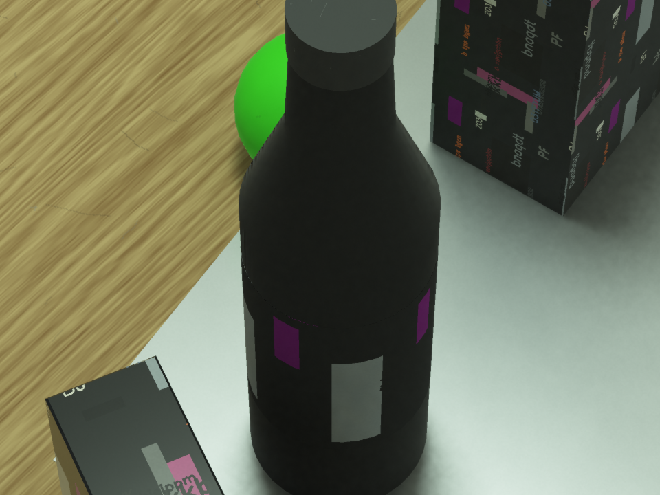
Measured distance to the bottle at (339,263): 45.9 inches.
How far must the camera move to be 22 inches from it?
23.9 inches
